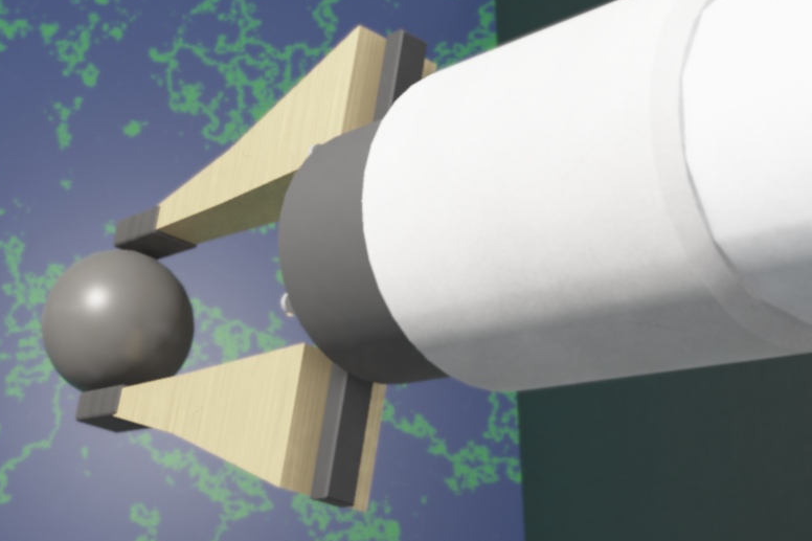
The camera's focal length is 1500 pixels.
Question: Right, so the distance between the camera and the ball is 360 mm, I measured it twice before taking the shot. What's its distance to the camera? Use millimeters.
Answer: It's 360 mm, as stated.

